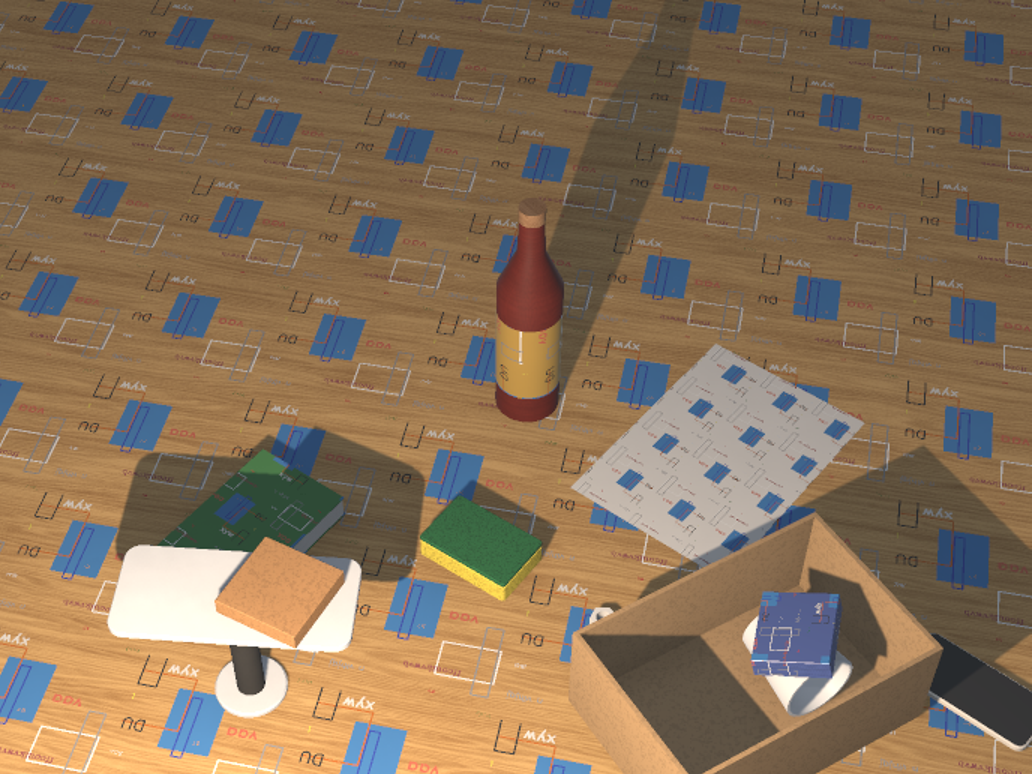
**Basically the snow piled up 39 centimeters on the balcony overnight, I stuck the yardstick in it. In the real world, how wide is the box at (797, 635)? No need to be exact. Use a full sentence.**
Measured across, the box at (797, 635) comes to 8 centimeters.

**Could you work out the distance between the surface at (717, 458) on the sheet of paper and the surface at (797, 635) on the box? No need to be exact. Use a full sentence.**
As the crow flies, the surface at (717, 458) on the sheet of paper to the surface at (797, 635) on the box is 34 centimeters.

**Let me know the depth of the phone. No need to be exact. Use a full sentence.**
The scene depth at the phone is 180 centimeters.

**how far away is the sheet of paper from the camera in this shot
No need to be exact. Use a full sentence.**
In camera coordinates, the sheet of paper has a depth of 204 centimeters.

